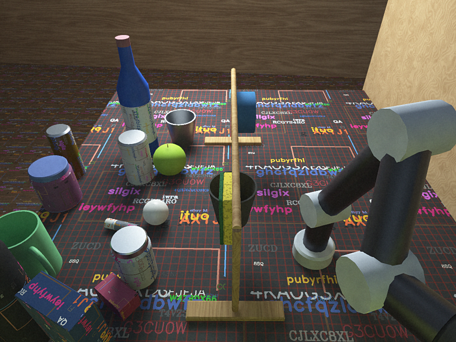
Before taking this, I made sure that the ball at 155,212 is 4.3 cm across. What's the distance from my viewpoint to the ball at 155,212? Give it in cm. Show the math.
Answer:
Physical size ≈ 4.3 cm (your figure)
Edge pixels: (143, 212), (168, 212)
Size in pixels = 168 - 143 = 25 px
Focal length ≈ 320 px
Distance = focal length · physical size / size in pixels = 320 · 4.3 / 25 = 55.0 cm
